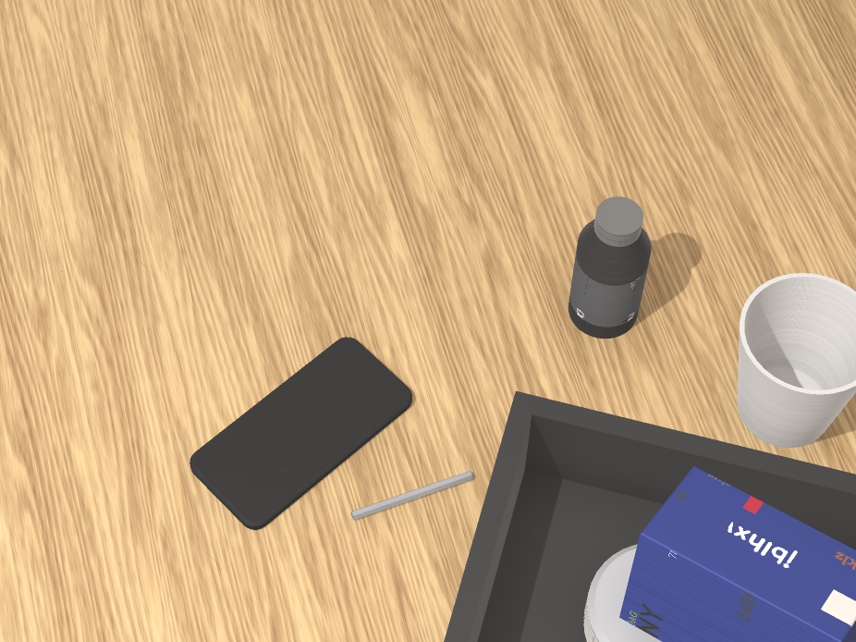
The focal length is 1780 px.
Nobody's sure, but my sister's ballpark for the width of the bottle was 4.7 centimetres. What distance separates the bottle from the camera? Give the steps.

Real span: about 4.7 cm
Endpoints: (574, 261), (646, 273)
Span in the image = sqrt((646 - 574)^2 + (273 - 261)^2) = 73 px
Depth = focal length * real span / span in the image = 1780 * 4.7 / 73 = 114.6 cm
